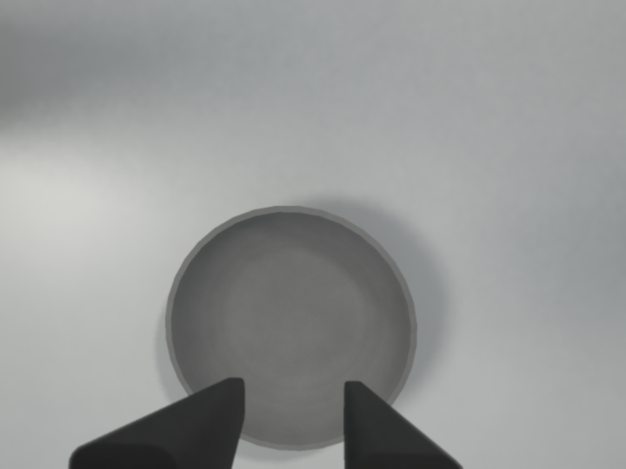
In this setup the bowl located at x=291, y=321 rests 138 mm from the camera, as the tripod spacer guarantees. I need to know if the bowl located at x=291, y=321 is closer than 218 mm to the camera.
Yes
